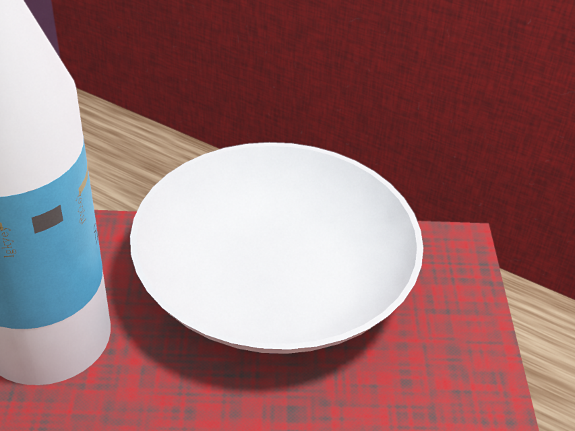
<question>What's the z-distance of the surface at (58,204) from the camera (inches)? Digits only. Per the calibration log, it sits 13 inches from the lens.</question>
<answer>13</answer>
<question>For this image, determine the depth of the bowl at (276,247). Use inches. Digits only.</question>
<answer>18</answer>
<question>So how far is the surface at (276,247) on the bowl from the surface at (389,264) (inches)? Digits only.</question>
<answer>2.4</answer>
